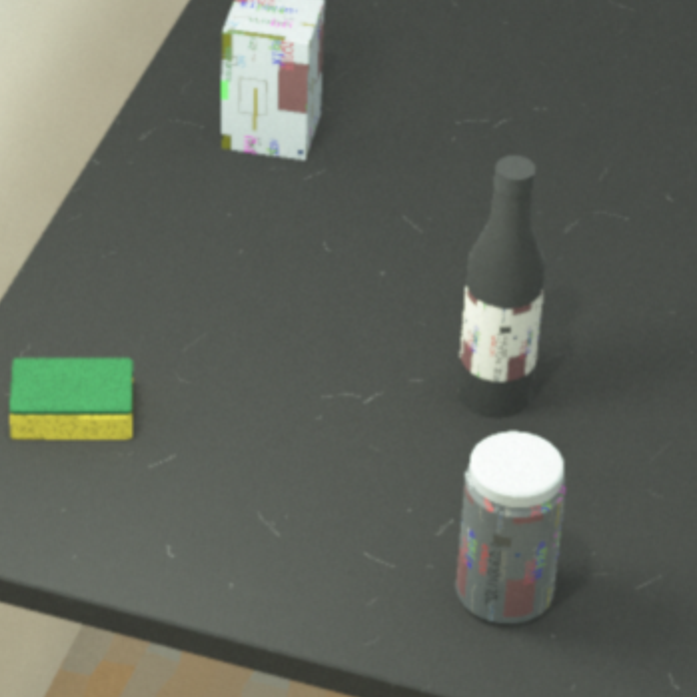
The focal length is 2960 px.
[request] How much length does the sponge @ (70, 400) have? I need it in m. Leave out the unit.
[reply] 0.1
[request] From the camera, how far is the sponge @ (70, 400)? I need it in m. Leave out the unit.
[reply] 2.35
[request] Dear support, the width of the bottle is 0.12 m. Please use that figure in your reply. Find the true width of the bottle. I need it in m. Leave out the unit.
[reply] 0.12
